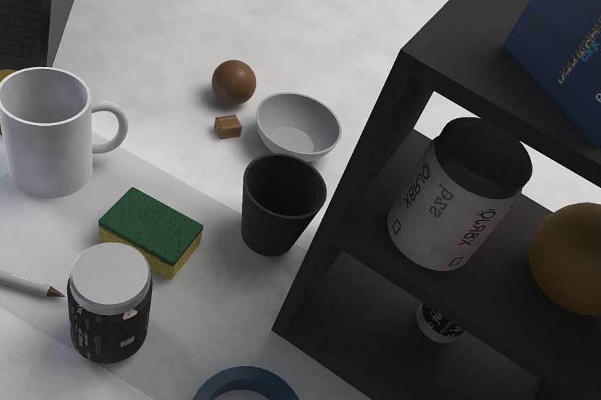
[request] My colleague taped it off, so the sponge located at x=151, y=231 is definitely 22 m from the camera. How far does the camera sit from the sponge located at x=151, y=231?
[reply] I think there's been a mix-up: it looks like 22.2 inches, not 22 m.
